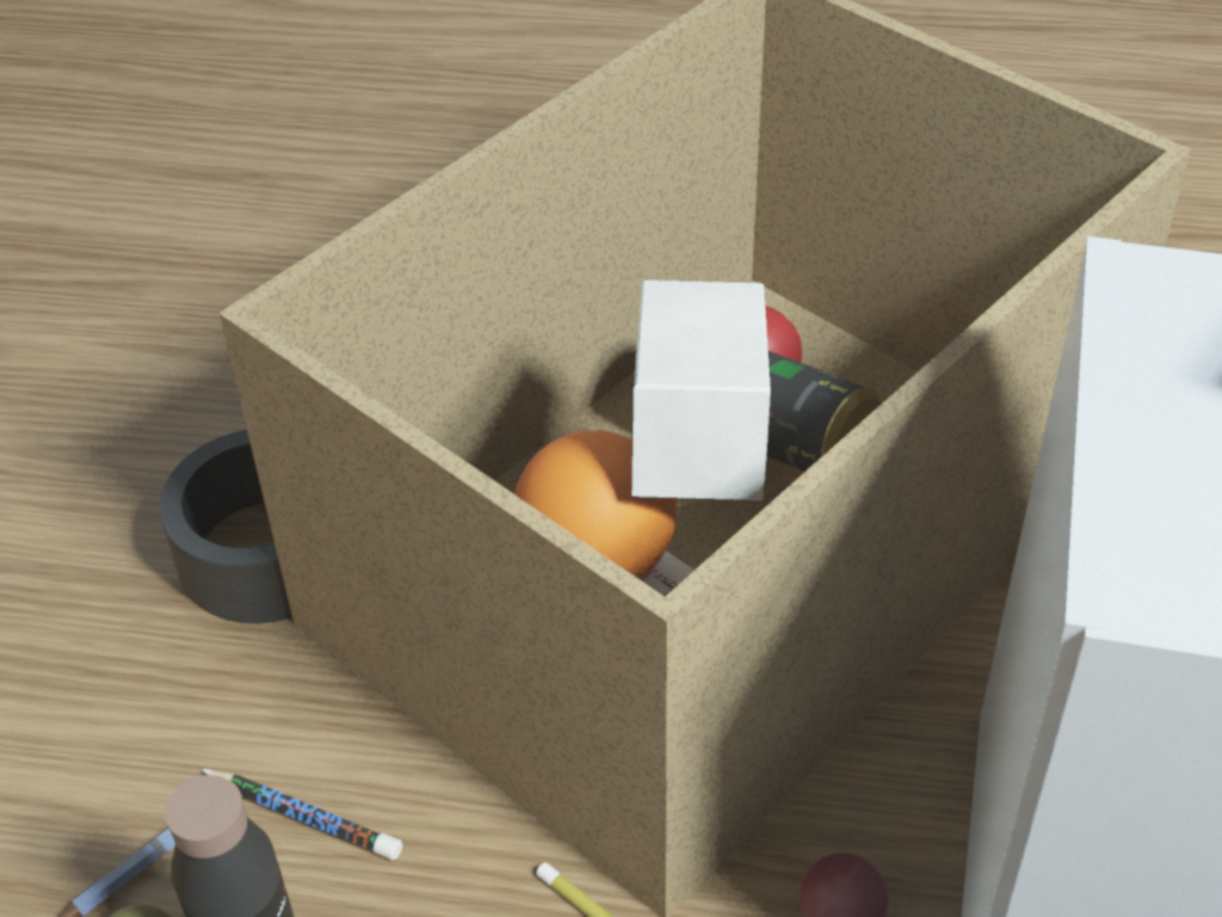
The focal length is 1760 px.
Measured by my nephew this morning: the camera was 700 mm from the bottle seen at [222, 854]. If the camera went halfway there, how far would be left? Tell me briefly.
That would be 350 mm.
